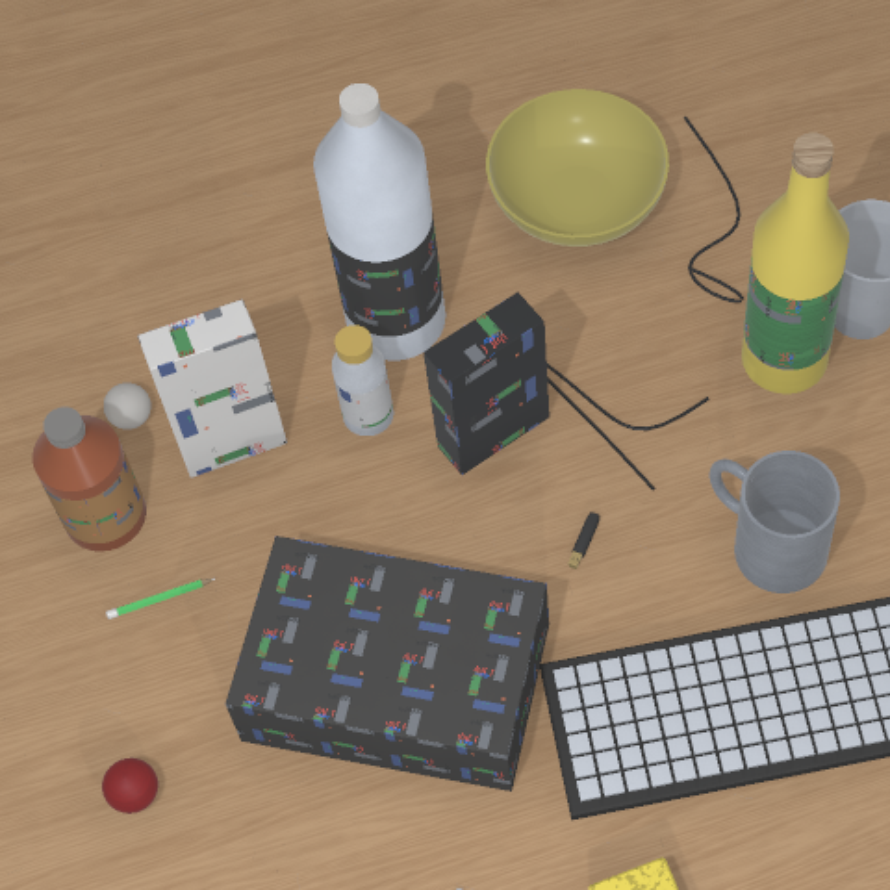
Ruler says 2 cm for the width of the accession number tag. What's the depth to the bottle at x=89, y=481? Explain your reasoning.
Real size ~ 6.8 cm
Edge pixels: (48, 497), (126, 458)
Size in the image = sqrt((126 - 48)**2 + (497 - 458)**2) = 87 px
Focal length ~ 2100 px
Depth = focal length * real size / size in the image = 2100 * 6.8 / 87 = 164.1 cm
